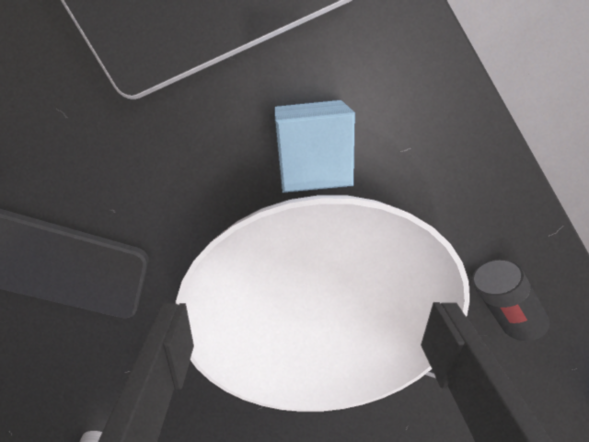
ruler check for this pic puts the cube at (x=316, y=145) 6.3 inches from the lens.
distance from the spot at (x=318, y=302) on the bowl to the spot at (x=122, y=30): 8.5 inches
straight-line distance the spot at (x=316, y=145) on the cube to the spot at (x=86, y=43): 5.2 inches
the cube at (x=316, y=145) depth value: 6.3 inches
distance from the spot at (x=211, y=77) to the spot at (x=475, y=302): 10.4 inches
